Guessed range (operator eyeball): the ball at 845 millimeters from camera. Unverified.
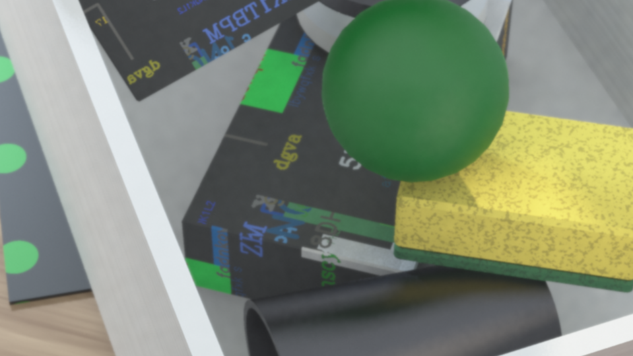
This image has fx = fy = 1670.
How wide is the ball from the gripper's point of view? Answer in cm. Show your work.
Distance ≈ 58.2 cm
Opposite edges: (334, 137), (495, 40)
Apparent size = sqrt((495 - 334)^2 + (137 - 40)^2) = 188 px
Actual size = distance * apparent size / focal length = 58.2 * 188 / 1670 = 6.6 cm
